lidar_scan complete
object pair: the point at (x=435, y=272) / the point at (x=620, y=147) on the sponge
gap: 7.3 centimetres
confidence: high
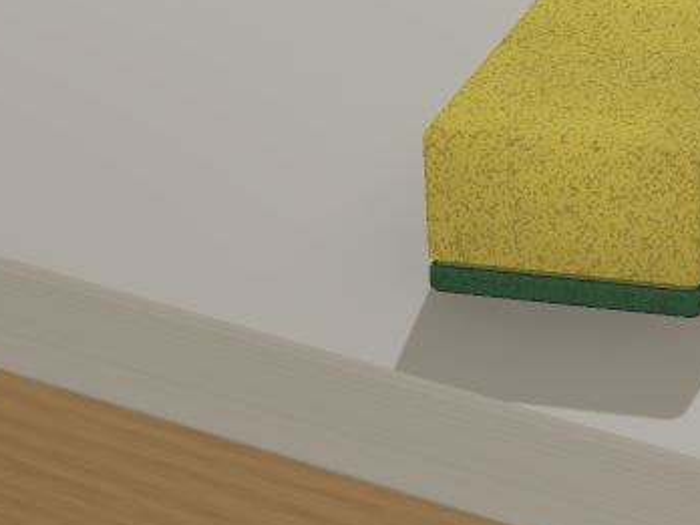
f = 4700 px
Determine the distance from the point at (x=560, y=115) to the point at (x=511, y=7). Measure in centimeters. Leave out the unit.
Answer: 22.9
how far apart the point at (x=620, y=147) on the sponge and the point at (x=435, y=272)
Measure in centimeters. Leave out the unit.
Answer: 7.3
